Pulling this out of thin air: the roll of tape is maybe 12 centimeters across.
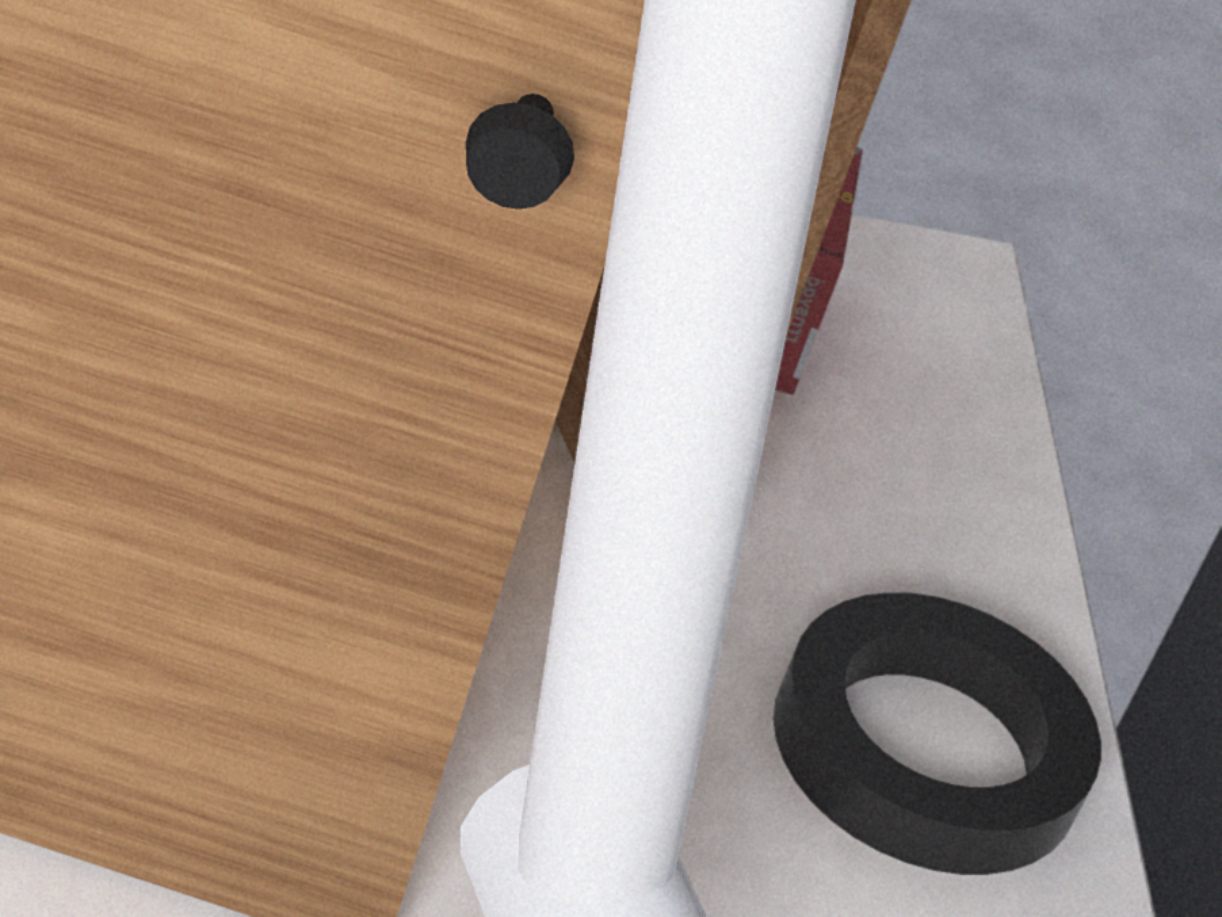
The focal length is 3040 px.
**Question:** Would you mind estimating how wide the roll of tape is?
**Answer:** 11.3 centimeters

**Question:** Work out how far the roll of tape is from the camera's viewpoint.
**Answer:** 106.1 centimeters

